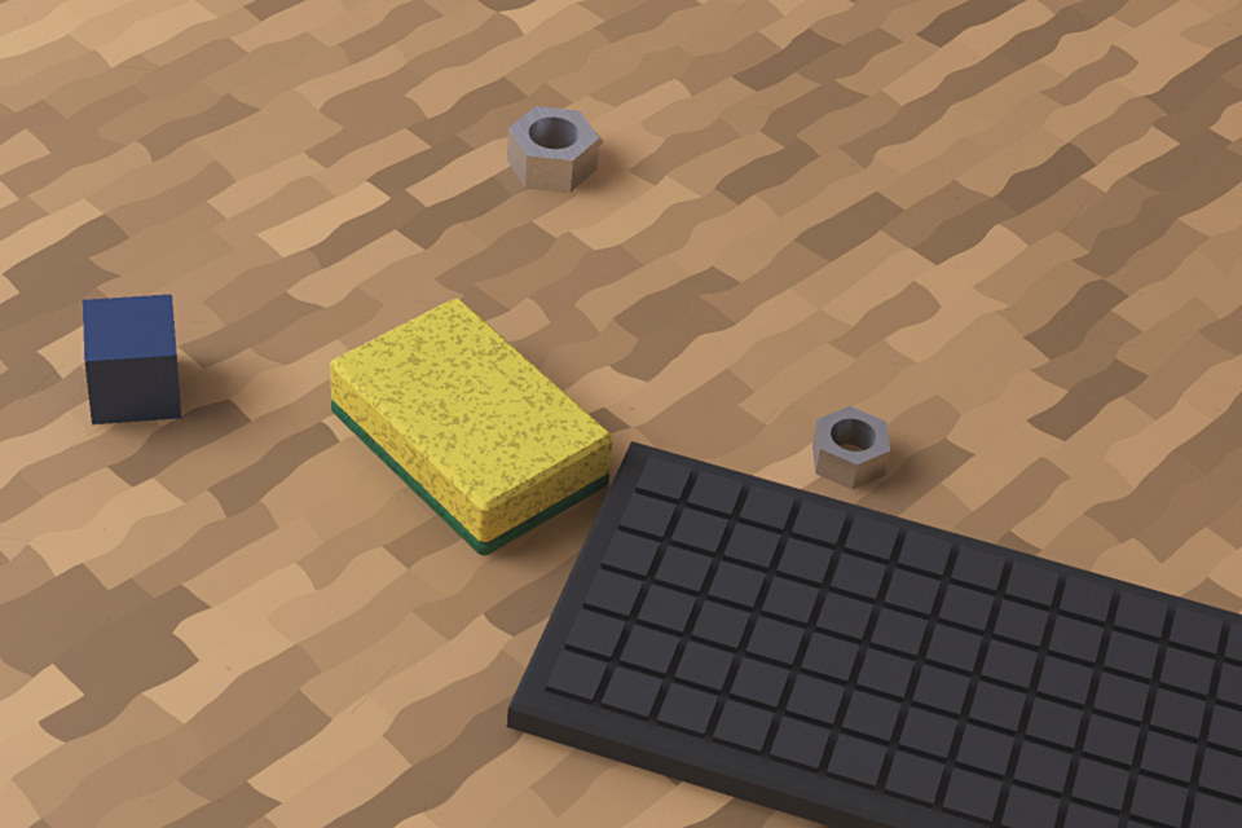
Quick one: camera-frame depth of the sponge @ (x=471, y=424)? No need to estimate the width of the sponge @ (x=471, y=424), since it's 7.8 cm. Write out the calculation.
True size = 7.8 cm (given)
Opposite edges: (408, 486), (529, 361)
Apparent size = √((529 − 408)² + (486 − 361)²) = 174 px
Focal length ≈ 2520 px
Distance from the camera = focal length × true size ÷ apparent size = 2520 × 7.8 ÷ 174 = 113.0 cm
